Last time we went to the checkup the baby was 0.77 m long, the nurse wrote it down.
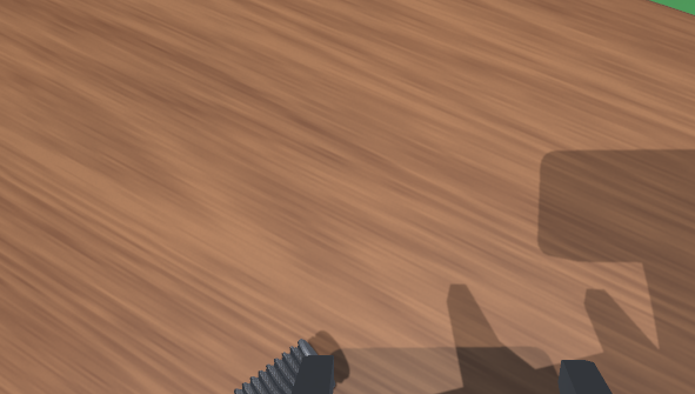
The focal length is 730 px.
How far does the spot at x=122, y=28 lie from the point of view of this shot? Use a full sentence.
The spot at x=122, y=28 sits 0.267 m from the camera.
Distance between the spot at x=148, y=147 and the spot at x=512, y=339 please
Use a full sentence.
Measured point to point, the spot at x=148, y=147 and the spot at x=512, y=339 are 0.133 m apart.
